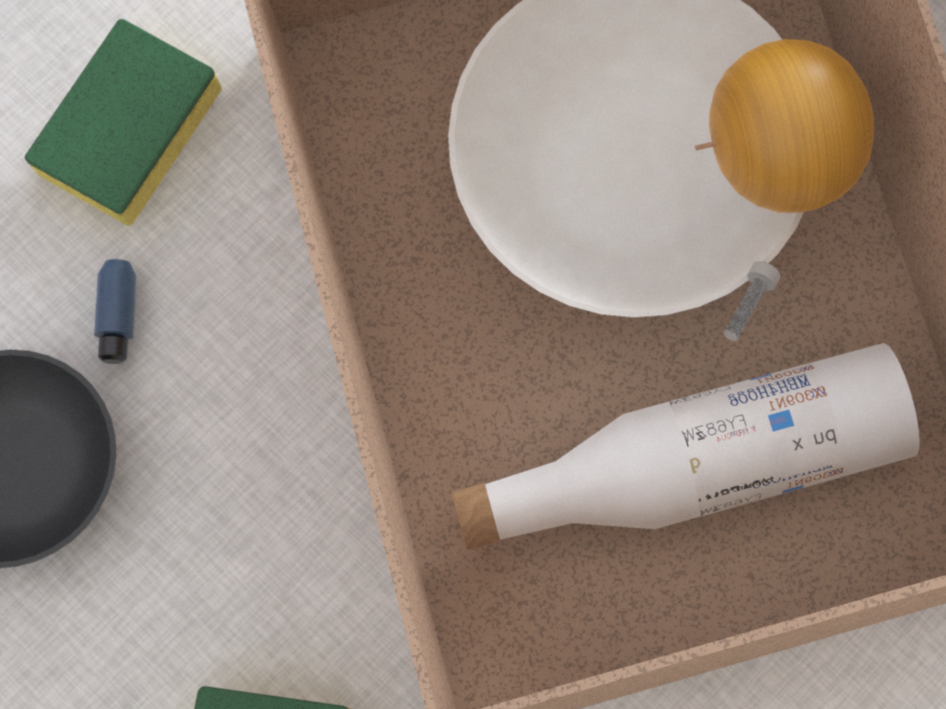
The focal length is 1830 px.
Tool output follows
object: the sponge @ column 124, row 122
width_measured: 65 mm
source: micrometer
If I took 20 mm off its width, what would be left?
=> 45 mm
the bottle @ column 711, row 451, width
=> About 59 mm
